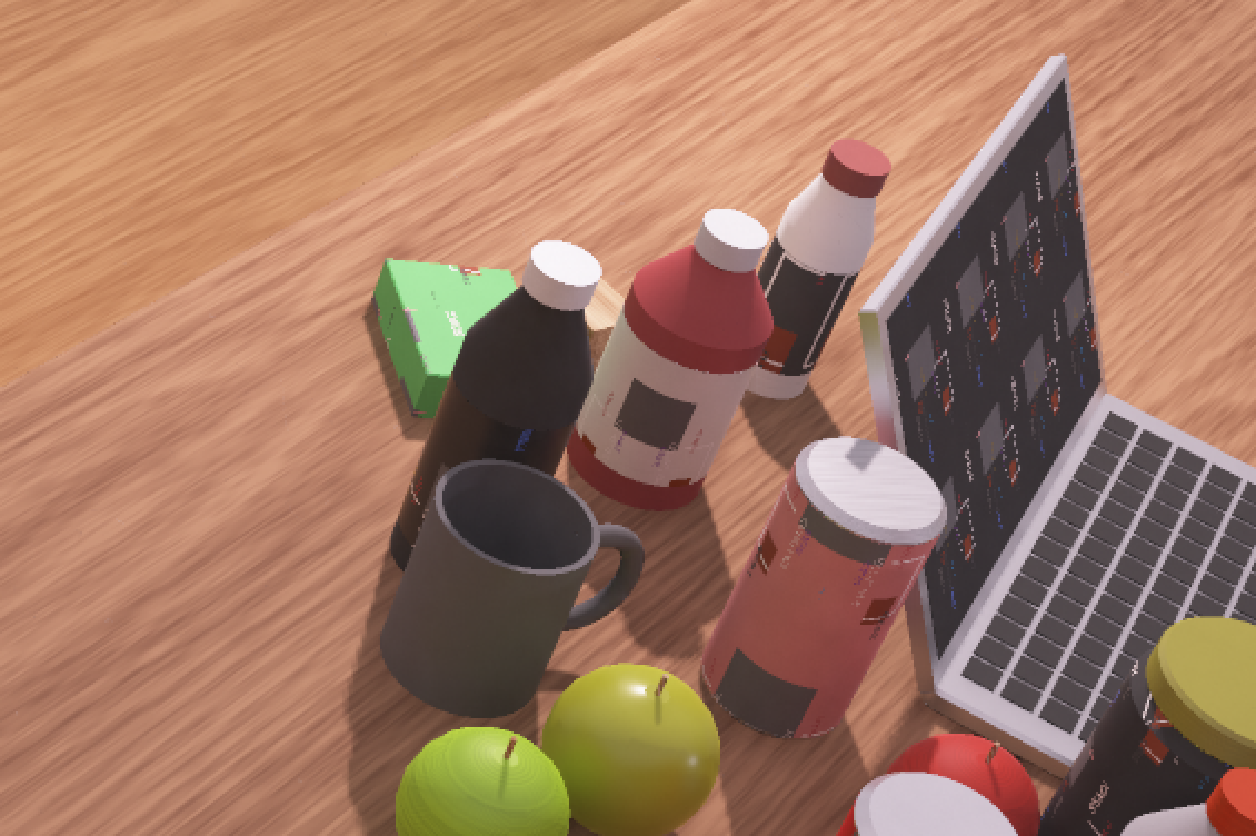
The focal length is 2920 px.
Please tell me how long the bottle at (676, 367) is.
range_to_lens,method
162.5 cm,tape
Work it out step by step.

Depth = 162.5 cm (your figure)
Edges: (618, 502), (742, 214)
Span in pixels = √((742 − 618)² + (502 − 214)²) = 314 px
True span = depth × span in pixels / focal length = 162.5 × 314 / 2920 = 17.5 cm
